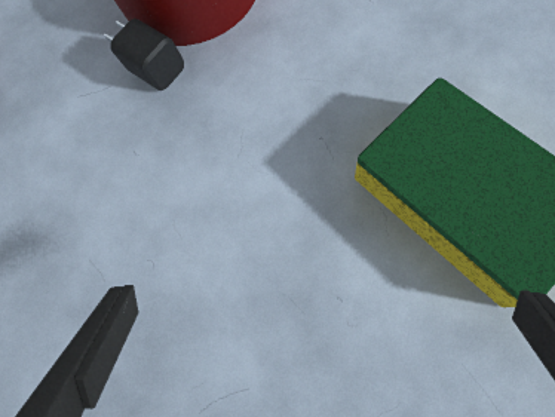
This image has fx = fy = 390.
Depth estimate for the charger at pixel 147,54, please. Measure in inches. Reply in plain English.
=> Measured from the camera, the charger at pixel 147,54 is 9.7 inches away.
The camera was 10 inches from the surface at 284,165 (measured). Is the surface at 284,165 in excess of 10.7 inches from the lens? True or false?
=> False
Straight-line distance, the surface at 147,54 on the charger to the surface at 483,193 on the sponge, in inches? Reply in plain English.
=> Measured point to point, the surface at 147,54 on the charger and the surface at 483,193 on the sponge are 8.5 inches apart.
